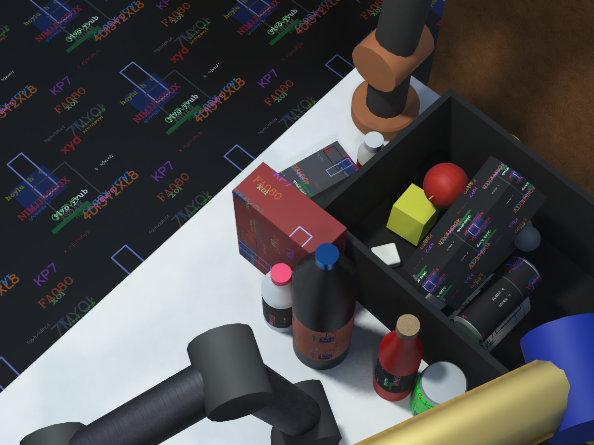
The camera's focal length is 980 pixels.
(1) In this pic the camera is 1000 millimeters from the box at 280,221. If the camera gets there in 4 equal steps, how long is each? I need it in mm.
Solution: 250
